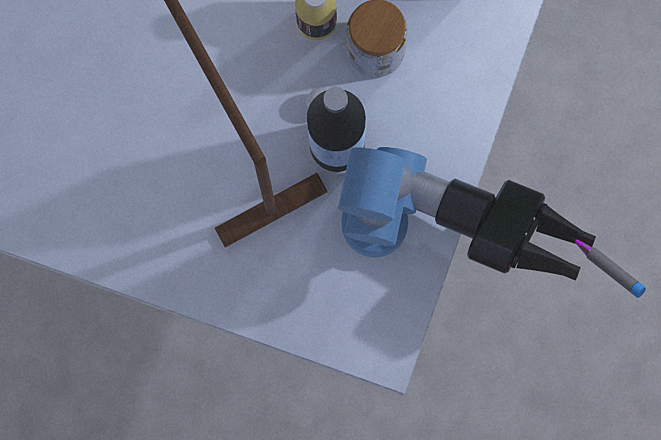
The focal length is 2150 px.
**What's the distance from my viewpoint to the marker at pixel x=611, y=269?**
Approximately 2.81 m.

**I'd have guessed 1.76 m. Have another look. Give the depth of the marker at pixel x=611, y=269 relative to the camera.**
Approximately 2.81 m.

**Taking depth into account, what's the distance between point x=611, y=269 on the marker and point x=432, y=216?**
Approximately 0.25 m.

